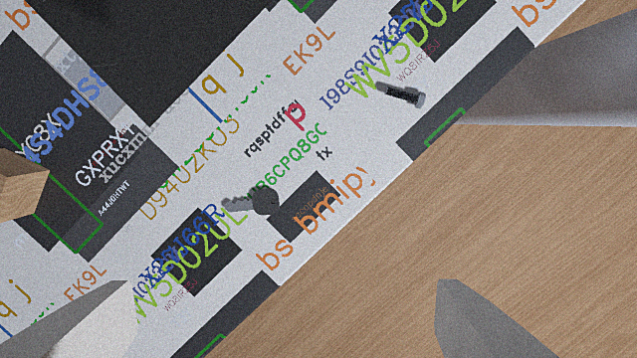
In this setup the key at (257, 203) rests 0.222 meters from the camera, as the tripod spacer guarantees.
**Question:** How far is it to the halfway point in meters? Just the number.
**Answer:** 0.111

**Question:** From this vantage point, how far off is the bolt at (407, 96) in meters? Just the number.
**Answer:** 0.206

